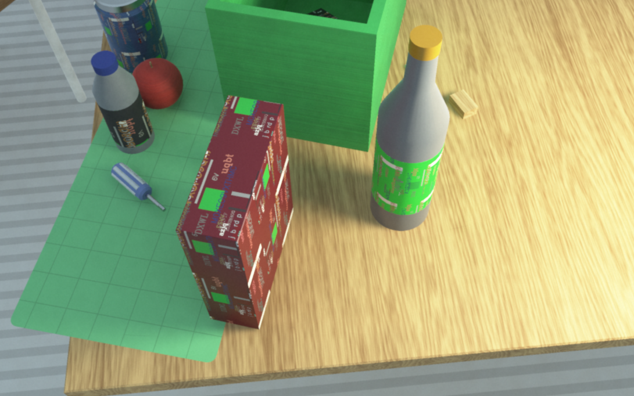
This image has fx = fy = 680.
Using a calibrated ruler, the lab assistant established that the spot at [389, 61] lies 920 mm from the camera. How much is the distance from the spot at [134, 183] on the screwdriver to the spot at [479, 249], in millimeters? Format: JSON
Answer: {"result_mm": 419}
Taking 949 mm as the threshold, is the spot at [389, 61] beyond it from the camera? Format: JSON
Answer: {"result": false}
